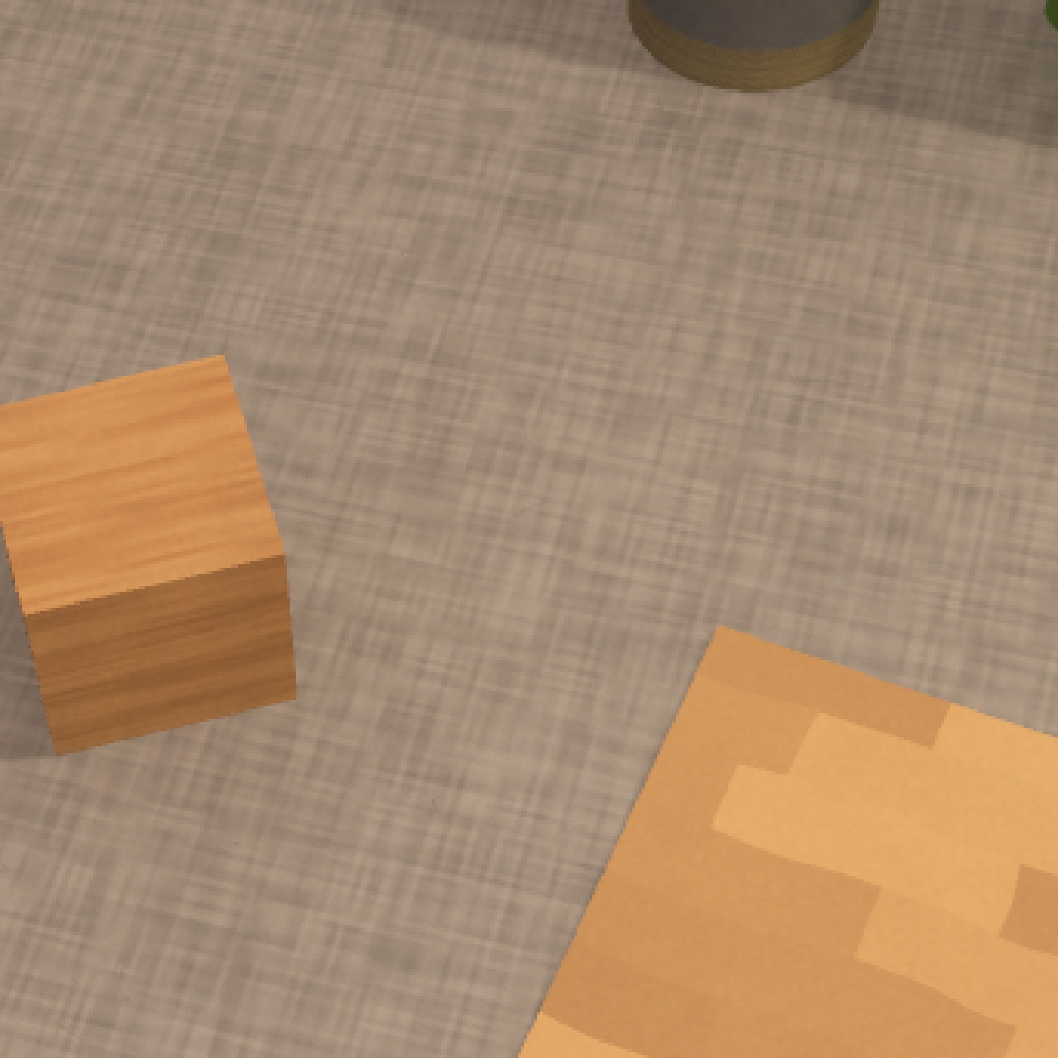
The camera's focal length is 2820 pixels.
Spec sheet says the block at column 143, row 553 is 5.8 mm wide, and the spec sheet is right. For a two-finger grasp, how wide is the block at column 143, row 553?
That 5.8 mm doesn't fit this picture. I'd estimate 5.8 cm.

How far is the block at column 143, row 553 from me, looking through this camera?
62.1 cm

